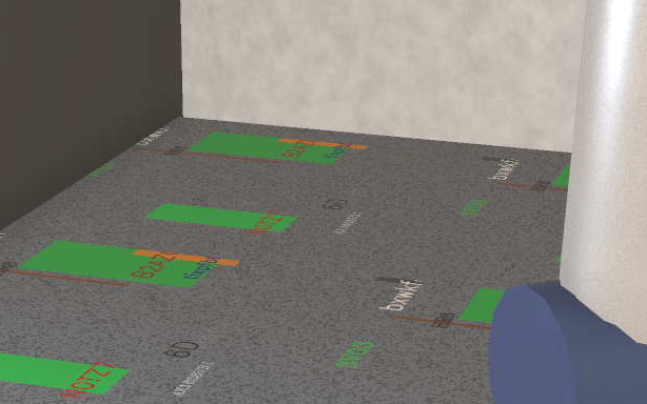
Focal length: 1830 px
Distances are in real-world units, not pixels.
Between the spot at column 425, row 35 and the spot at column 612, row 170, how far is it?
Around 307.8 centimetres.

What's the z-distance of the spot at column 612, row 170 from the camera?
Around 90.2 centimetres.

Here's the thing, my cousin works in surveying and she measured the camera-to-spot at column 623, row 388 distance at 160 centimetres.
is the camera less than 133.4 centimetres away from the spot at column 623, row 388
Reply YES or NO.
NO.

